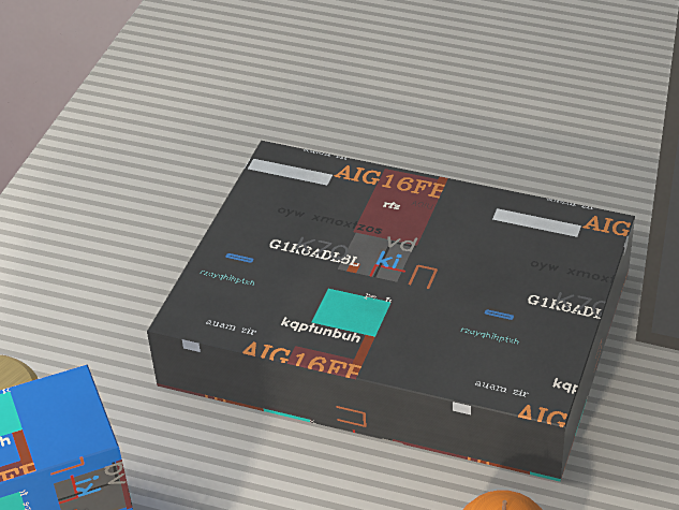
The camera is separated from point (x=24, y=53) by 215 centimeters.
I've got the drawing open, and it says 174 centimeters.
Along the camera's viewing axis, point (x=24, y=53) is 174 centimeters out.
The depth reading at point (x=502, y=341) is 84 centimeters.
